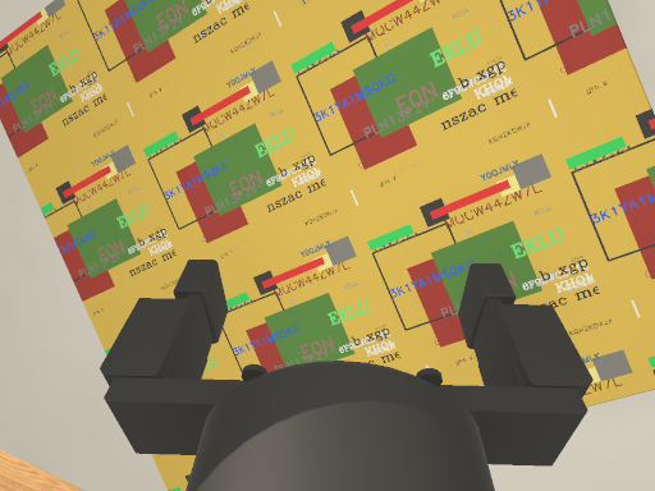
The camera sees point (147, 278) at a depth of 18.2cm.
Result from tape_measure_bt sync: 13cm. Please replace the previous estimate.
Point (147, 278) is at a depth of 13cm.
